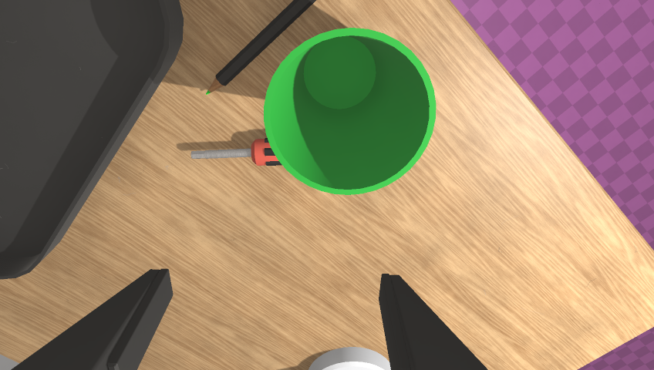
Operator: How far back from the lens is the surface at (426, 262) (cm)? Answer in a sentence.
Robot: Its depth is about 35 cm.
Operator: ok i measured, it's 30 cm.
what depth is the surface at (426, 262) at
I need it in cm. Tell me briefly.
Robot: Based on your figure, 30 cm.
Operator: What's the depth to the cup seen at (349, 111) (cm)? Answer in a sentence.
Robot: The depth is 23.6 cm.
